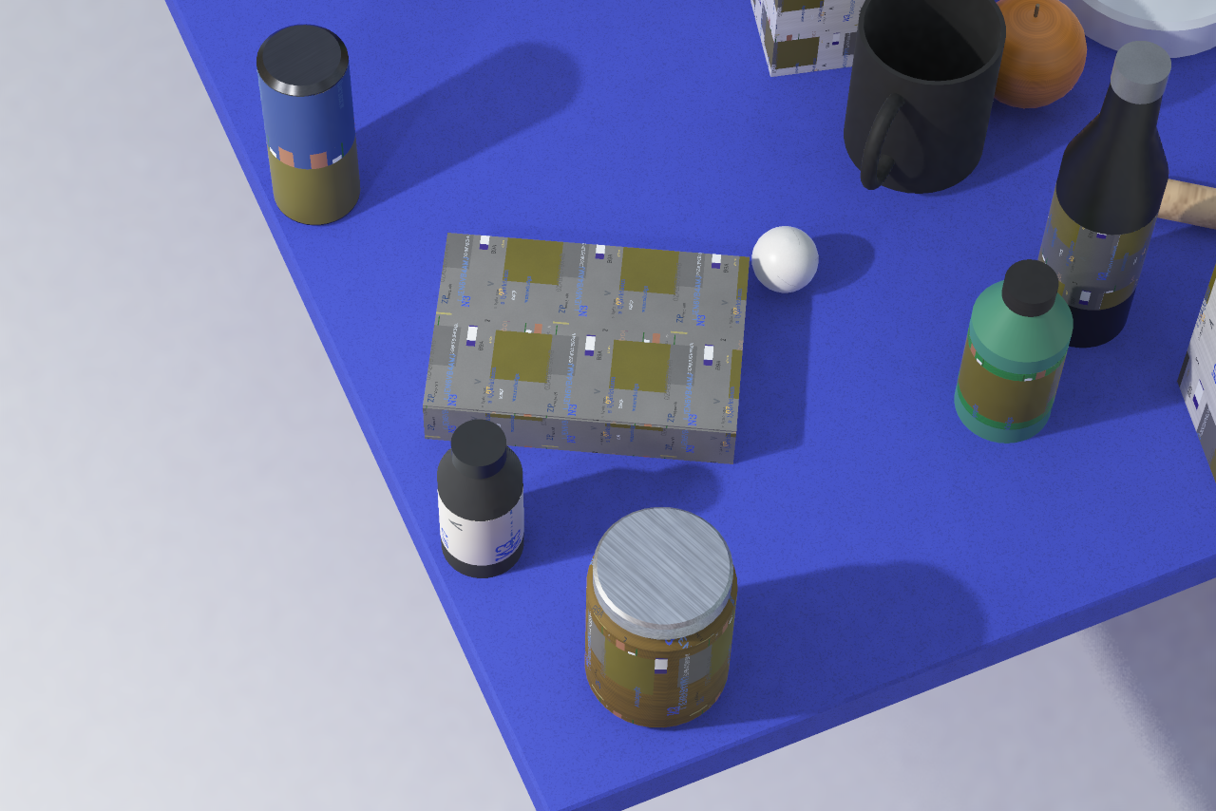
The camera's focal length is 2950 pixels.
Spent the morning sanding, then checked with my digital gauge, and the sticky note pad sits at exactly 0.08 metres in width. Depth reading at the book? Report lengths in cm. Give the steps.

Physical size ≈ 17.9 cm
Opposite edges: (433, 335), (741, 360)
Apparent size = √((741 - 433)² + (360 - 335)²) = 309 px
Distance from the camera = focal length · physical size / apparent size = 2950 · 17.9 / 309 = 170.9 cm
